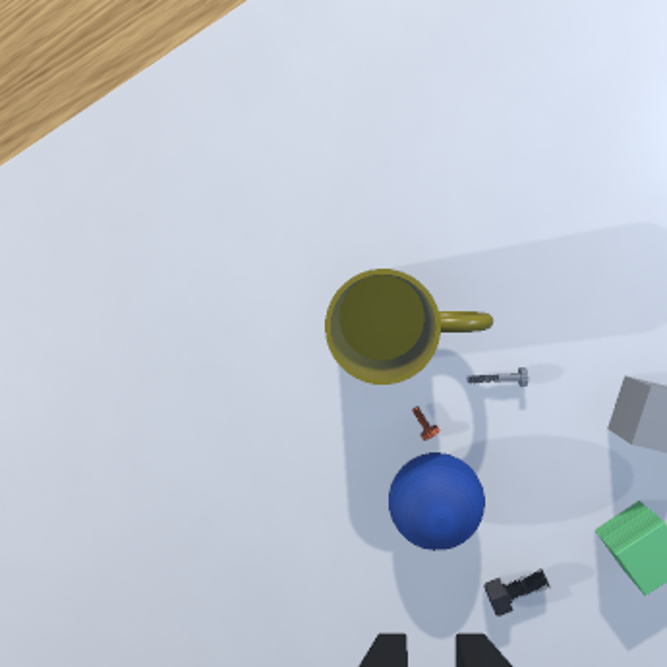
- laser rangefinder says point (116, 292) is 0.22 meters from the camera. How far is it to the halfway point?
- 0.11 meters
